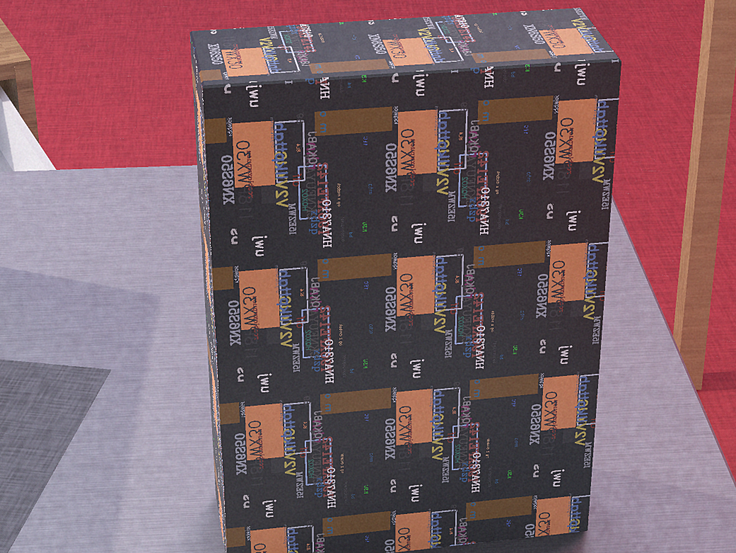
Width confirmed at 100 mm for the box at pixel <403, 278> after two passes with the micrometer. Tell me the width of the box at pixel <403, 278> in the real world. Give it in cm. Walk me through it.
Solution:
Actual size ≈ 10.0 cm, as given
So the width is 10.0 cm.
